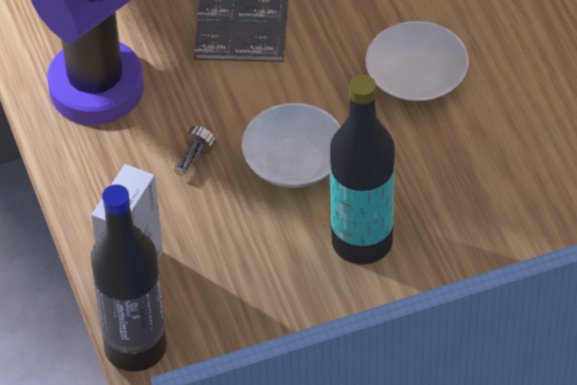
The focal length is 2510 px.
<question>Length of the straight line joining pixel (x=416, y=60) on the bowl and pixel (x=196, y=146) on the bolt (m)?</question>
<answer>approximately 0.32 metres</answer>
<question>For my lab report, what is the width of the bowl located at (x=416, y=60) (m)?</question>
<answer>approximately 0.13 metres</answer>
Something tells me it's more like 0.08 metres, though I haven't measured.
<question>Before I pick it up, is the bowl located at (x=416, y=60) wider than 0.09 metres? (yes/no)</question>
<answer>yes</answer>
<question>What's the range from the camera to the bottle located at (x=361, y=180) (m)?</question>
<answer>approximately 2.94 metres</answer>
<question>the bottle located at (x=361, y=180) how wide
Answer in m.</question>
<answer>approximately 0.07 metres</answer>
